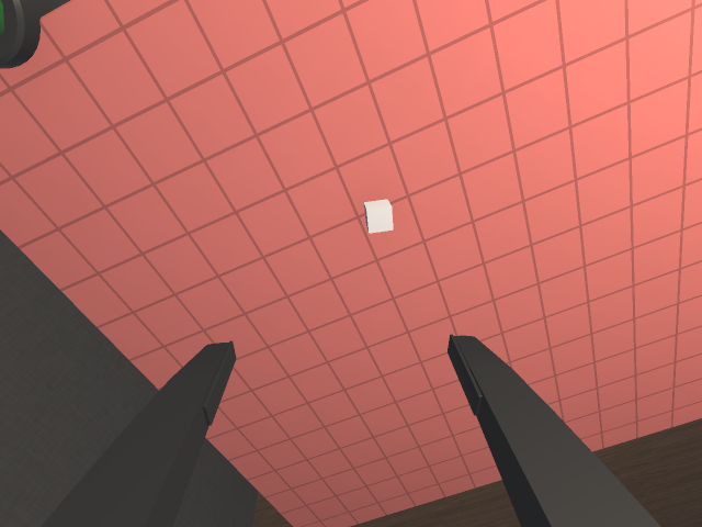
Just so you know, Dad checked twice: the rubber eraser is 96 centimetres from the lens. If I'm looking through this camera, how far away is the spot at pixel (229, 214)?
Maybe 37 centimetres.
